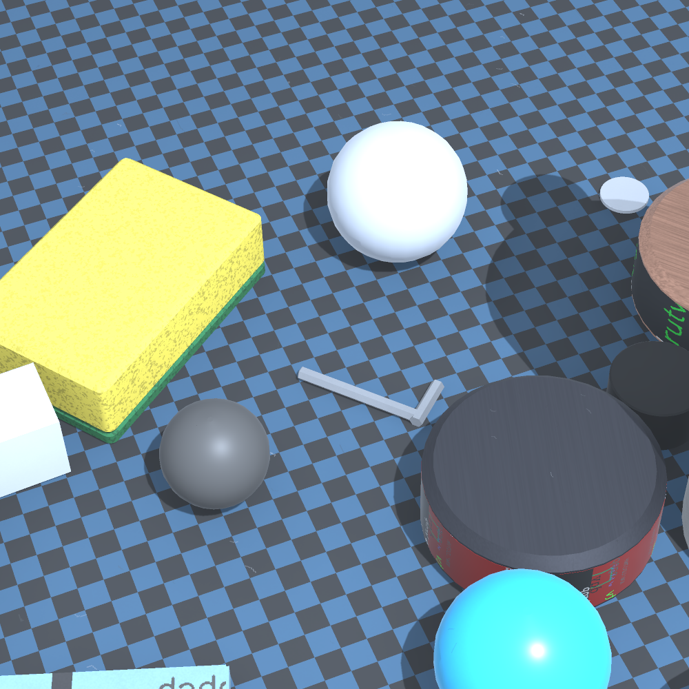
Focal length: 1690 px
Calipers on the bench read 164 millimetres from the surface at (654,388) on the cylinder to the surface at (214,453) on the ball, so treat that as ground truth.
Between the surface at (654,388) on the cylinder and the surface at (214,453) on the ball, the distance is 164 millimetres.
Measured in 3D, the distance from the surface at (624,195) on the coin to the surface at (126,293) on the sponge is 219 millimetres.
